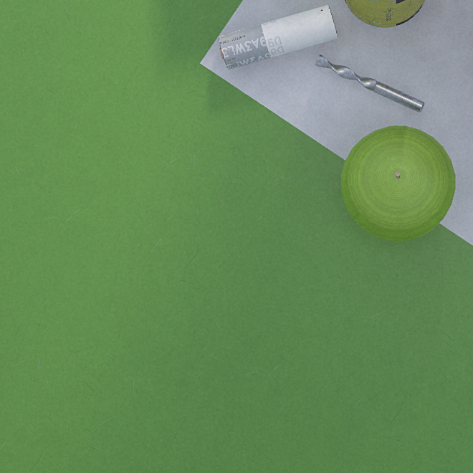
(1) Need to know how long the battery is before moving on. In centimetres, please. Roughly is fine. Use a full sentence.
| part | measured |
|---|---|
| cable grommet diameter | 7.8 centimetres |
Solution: The span of the battery along its longest direction is 7 centimetres.
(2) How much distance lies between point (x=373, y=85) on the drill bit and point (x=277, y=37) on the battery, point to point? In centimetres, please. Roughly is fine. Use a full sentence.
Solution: The vector from point (x=373, y=85) on the drill bit to point (x=277, y=37) on the battery has a length of 7 centimetres.
